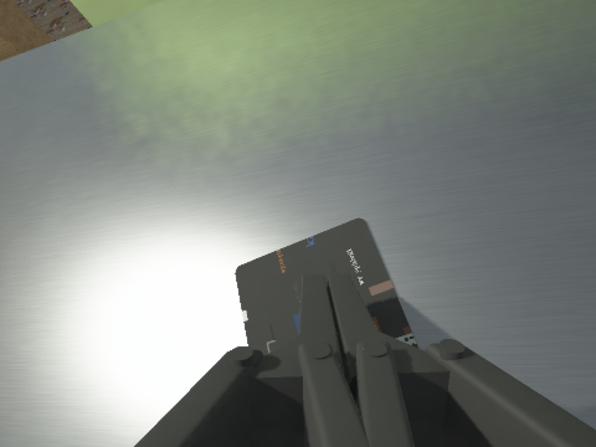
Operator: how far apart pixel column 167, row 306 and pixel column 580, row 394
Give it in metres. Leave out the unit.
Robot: 0.14
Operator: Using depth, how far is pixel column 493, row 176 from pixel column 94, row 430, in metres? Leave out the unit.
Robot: 0.17
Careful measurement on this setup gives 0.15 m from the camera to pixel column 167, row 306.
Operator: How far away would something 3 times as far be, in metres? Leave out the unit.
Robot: 0.45
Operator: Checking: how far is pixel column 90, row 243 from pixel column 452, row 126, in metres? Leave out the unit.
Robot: 0.17
